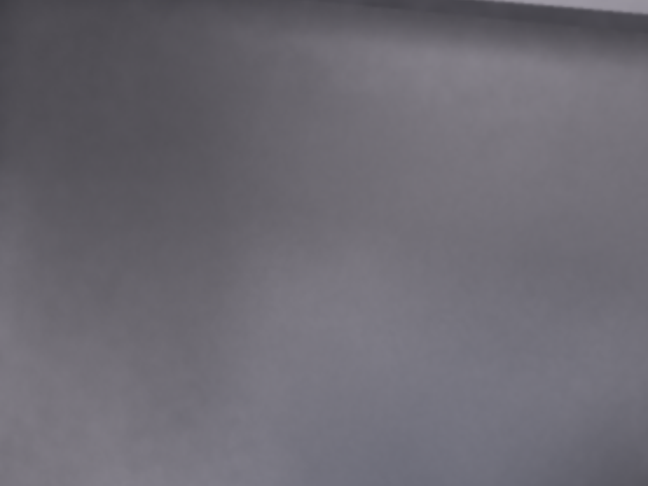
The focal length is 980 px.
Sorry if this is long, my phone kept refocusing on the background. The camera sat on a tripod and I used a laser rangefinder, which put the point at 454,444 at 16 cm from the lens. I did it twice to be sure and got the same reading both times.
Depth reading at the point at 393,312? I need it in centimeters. 16.5
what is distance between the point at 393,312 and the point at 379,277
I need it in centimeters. 0.6
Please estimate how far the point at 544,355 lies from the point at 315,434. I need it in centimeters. 4.5
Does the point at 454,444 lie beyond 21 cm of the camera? No
